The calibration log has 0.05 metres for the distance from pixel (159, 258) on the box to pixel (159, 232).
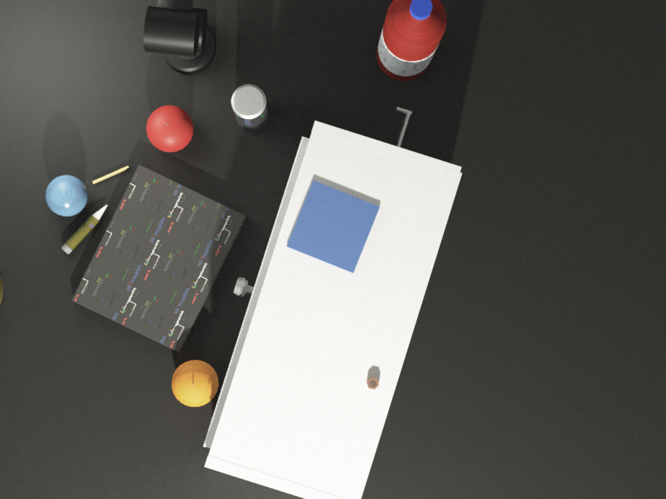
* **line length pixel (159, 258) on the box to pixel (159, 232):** 0.05 metres
